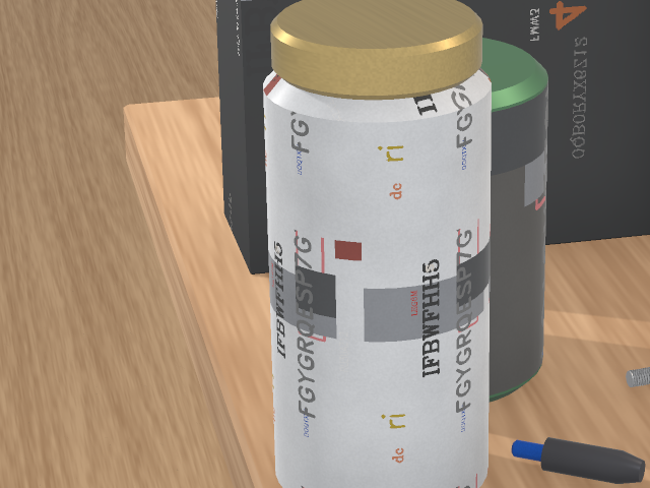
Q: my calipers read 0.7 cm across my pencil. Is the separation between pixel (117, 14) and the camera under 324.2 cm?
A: no
